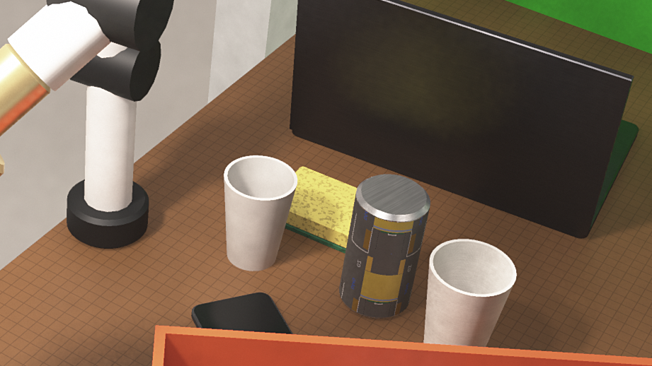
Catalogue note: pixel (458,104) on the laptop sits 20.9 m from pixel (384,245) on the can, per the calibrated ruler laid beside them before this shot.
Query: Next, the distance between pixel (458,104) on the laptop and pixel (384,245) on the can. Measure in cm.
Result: About 20.9 cm, going by the photo. Is 20.9 m a typo?
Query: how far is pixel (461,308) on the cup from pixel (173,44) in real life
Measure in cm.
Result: My estimate is 210.3 cm.
